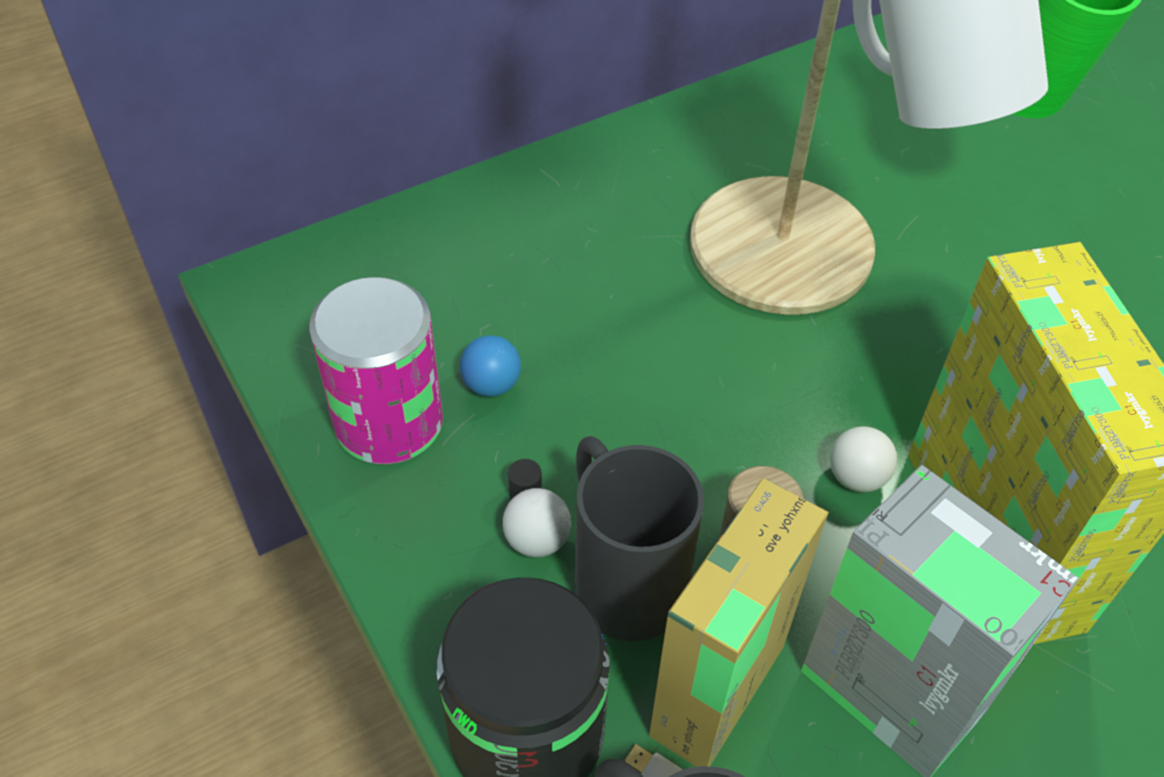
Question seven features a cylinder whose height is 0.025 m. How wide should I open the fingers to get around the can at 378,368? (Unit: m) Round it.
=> 0.07 m
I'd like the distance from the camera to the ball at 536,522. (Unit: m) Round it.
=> 0.73 m
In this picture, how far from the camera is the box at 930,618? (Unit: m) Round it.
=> 0.58 m
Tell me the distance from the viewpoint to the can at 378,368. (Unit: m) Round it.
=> 0.72 m
